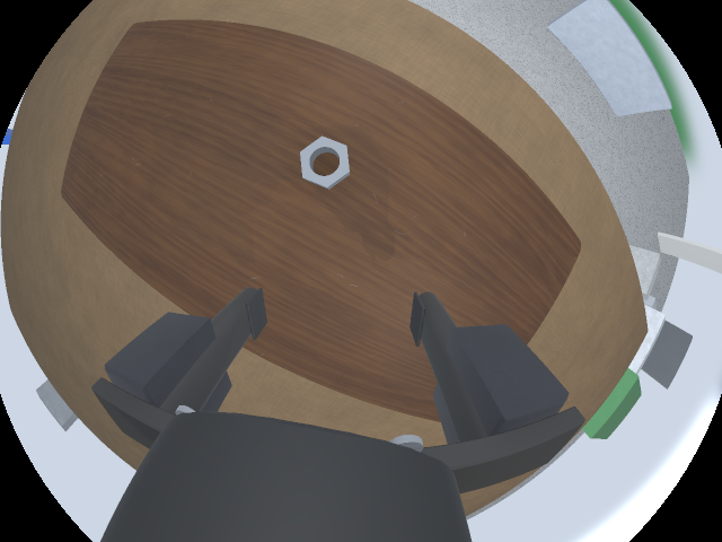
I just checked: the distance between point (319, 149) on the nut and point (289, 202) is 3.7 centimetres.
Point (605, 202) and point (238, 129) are 33.5 centimetres apart.
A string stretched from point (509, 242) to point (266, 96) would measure 19.5 centimetres.
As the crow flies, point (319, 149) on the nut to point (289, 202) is 3.7 centimetres.
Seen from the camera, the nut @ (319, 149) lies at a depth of 11.9 centimetres.
